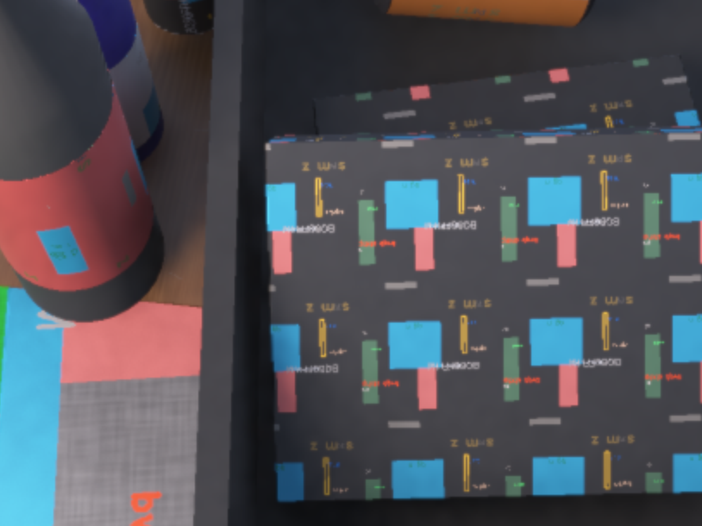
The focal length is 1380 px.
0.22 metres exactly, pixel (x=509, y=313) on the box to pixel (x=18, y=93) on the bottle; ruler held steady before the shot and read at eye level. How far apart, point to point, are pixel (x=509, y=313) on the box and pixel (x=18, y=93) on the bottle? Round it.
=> 0.22 metres
